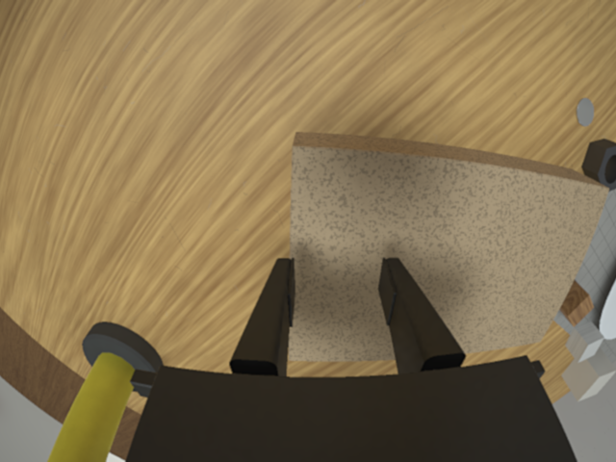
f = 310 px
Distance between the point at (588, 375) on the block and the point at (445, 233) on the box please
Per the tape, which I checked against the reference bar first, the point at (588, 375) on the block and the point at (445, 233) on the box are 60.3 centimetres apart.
The answer is 60.3 centimetres.

